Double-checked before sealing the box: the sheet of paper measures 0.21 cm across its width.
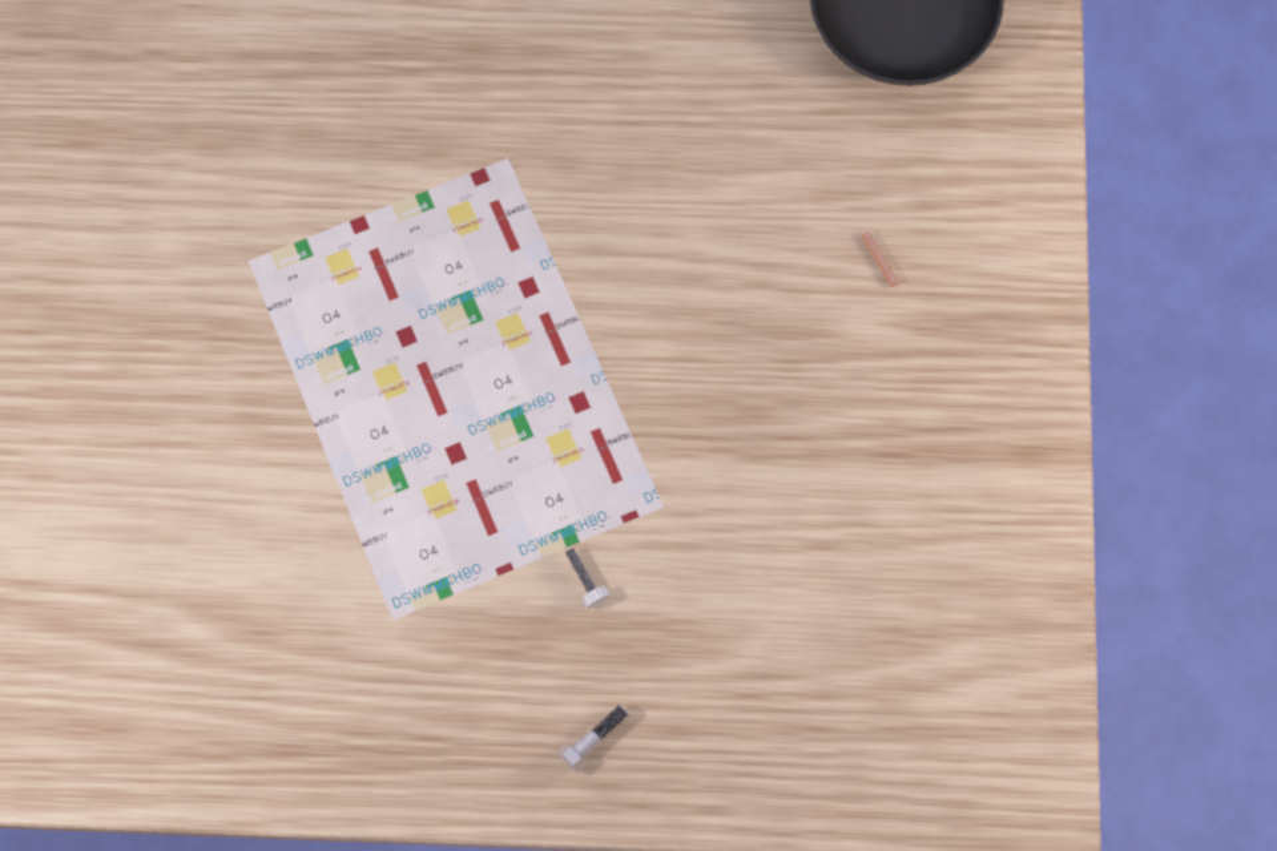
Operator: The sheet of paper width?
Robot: About 0.21 m, going by the photo. Is 0.21 cm a typo?
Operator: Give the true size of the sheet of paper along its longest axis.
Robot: 0.29 m
